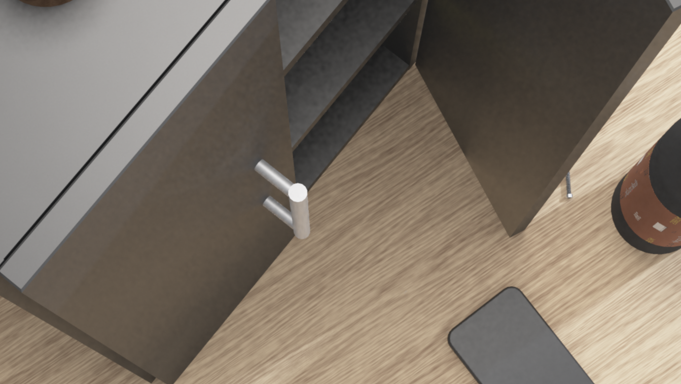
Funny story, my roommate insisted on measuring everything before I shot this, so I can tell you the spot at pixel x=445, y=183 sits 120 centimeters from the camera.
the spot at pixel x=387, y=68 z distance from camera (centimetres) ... 120
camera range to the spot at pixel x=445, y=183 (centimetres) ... 120
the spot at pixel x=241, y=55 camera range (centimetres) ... 65
